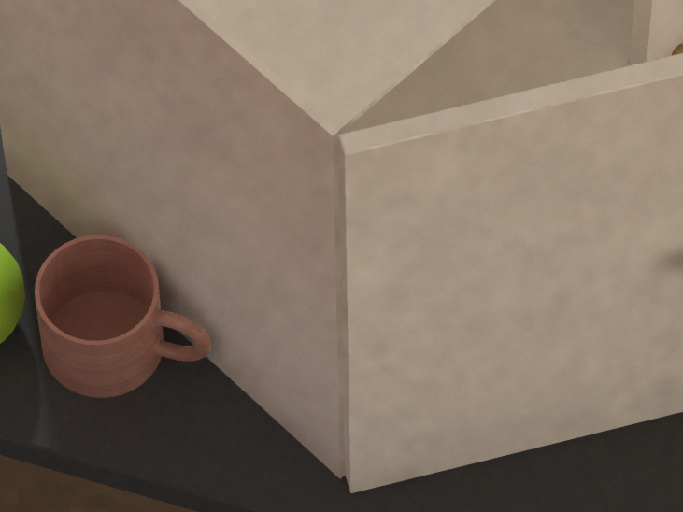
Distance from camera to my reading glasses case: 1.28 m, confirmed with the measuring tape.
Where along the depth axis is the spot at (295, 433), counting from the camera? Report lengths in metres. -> 3.13
